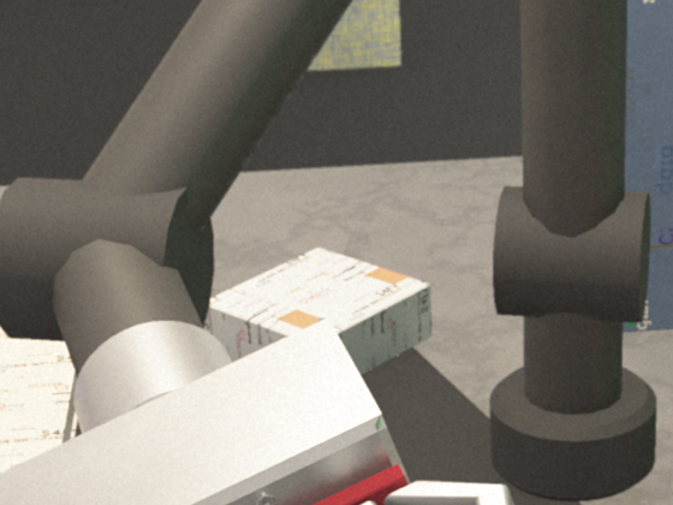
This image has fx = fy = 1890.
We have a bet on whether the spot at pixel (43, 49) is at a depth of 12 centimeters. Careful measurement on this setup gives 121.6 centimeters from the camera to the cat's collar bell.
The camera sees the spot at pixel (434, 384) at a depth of 87.3 centimeters.
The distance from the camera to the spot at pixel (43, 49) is 355.8 centimeters.
